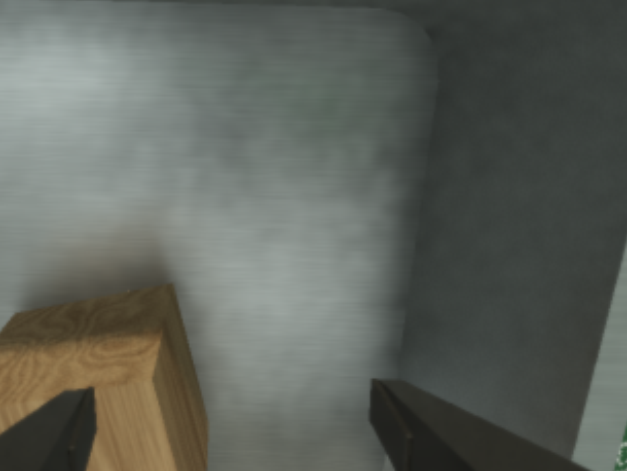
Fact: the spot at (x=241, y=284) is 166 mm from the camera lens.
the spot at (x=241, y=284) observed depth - 166 mm
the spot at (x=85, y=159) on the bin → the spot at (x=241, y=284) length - 60 mm
